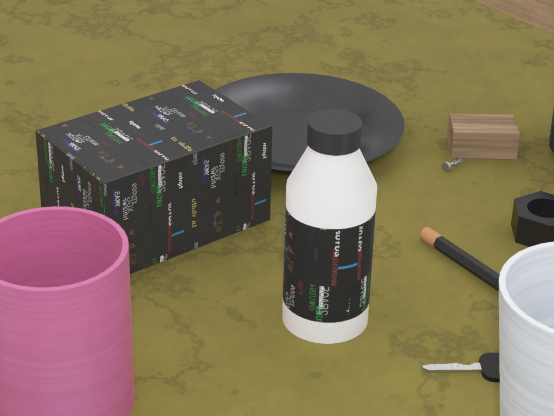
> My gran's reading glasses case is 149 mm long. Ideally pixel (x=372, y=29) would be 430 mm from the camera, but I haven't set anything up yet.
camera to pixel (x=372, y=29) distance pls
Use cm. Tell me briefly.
Relative to the camera, pixel (x=372, y=29) sits at a depth of 118.7 cm.
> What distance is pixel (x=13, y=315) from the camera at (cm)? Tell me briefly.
The camera is separated from pixel (x=13, y=315) by 67.8 cm.
